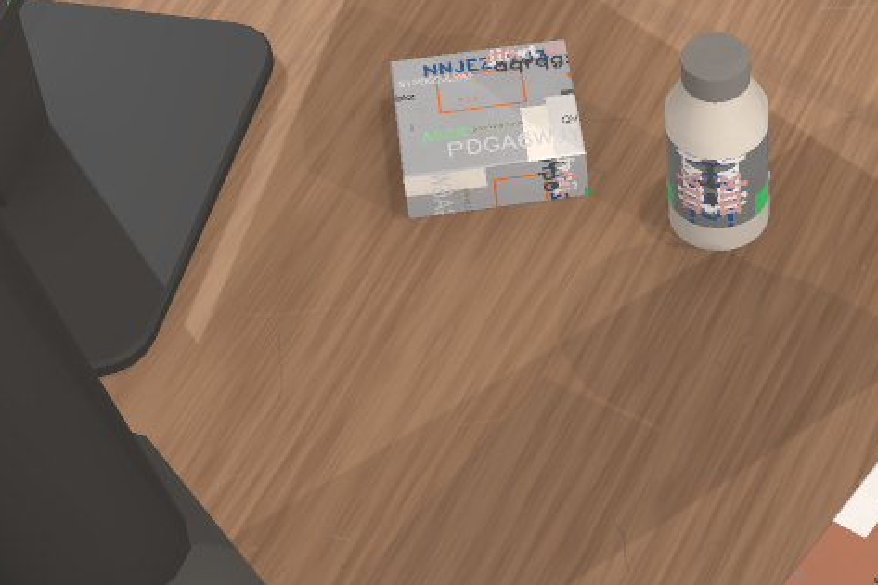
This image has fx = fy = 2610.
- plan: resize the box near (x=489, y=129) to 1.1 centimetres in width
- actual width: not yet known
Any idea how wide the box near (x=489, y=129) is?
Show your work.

Distance from the camera ≈ 119.3 cm
Edge pixels: (400, 140), (578, 116)
Apparent size = √((578 - 400)² + (140 - 116)²) = 180 px
True size = distance from the camera · apparent size / focal length = 119.3 · 180 / 2610 = 8.2 cm
